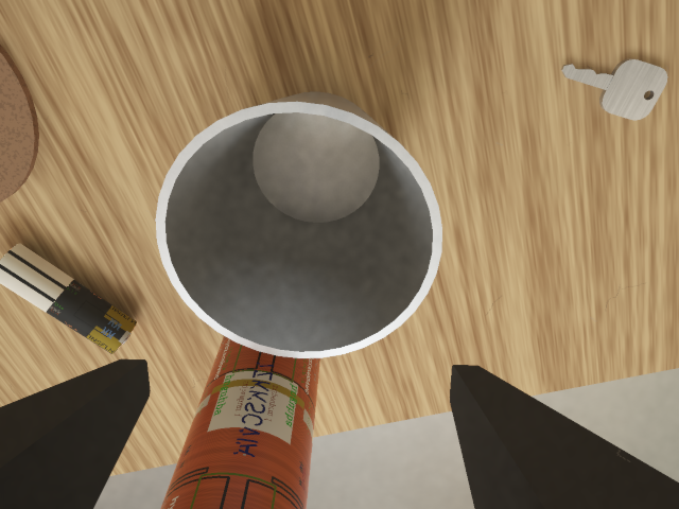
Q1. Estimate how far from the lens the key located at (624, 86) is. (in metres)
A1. roughly 0.217 metres

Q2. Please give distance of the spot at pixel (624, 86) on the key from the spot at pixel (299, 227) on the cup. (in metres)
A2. roughly 0.153 metres

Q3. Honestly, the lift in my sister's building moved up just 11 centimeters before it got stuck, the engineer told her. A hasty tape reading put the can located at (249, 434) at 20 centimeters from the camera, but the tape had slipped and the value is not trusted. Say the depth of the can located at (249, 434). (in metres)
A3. roughly 0.195 metres

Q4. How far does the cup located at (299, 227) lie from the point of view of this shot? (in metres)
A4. roughly 0.245 metres

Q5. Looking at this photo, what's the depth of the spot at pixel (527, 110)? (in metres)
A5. roughly 0.226 metres

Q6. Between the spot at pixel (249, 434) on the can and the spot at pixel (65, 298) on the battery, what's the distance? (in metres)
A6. roughly 0.13 metres

